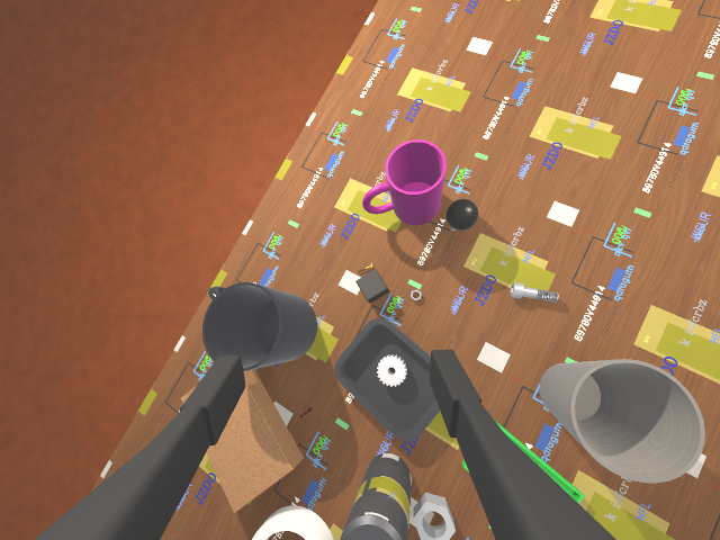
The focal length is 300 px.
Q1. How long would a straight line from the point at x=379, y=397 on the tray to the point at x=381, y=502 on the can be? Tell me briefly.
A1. About 124mm, straight-line.

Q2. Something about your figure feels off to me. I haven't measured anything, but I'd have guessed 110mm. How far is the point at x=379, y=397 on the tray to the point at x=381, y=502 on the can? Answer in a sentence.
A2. It comes to 124mm.

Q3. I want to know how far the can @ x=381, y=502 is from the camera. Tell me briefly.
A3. Estimated at 254mm.

